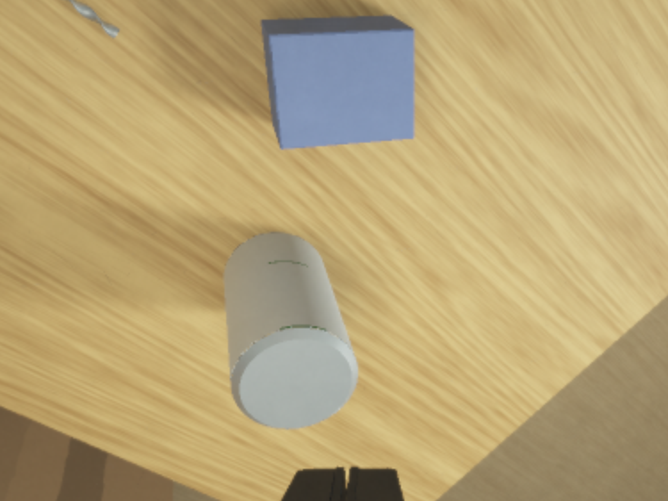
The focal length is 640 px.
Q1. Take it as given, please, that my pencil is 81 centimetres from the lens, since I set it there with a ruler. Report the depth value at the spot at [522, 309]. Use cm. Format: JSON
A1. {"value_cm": 49.4}

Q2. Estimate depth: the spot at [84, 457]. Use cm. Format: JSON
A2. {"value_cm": 93.8}

